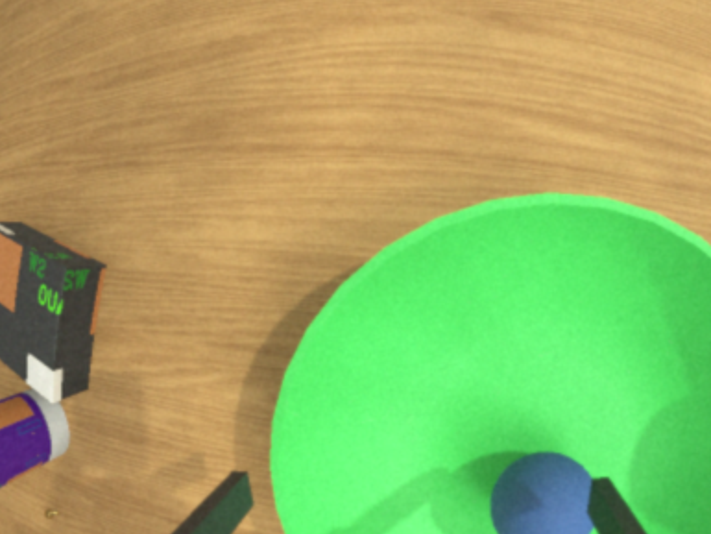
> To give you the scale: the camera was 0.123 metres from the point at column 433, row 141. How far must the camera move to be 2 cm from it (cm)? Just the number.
10.3
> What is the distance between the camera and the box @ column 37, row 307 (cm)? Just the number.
13.6
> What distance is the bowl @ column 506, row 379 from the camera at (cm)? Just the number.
11.4
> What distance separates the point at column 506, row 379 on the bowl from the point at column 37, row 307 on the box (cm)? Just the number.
16.5
